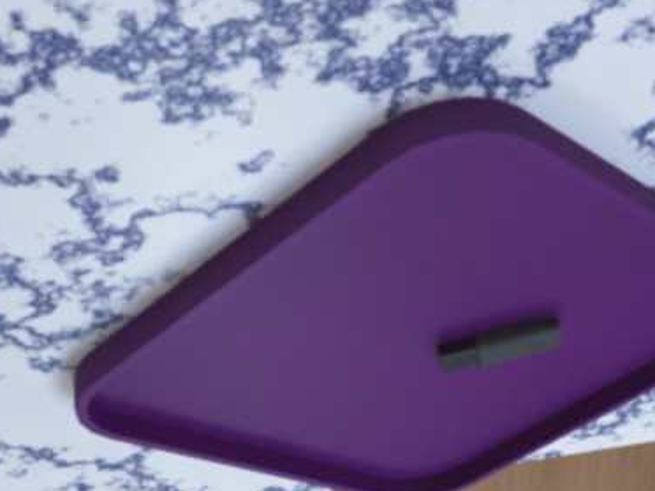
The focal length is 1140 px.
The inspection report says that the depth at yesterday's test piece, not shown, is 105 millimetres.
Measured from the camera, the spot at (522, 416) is 413 millimetres away.
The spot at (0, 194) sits 266 millimetres from the camera.
